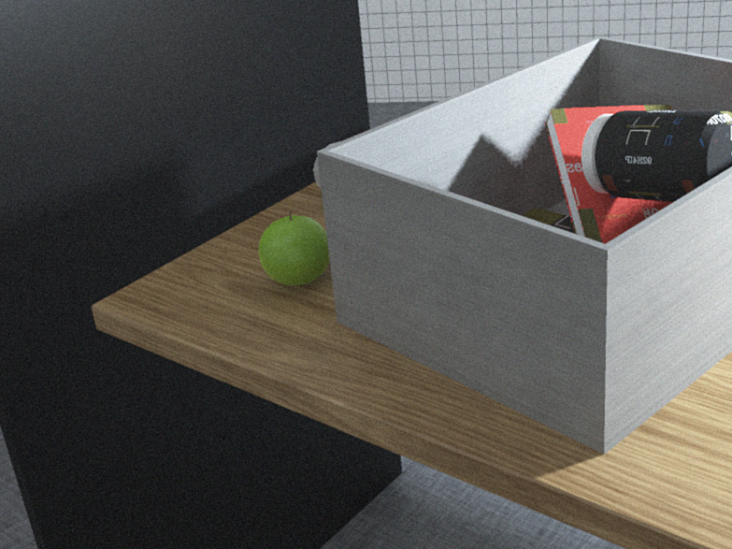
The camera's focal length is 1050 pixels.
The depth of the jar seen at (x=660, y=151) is 87 cm.
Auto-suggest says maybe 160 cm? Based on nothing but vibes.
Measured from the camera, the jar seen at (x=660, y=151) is 87 cm away.
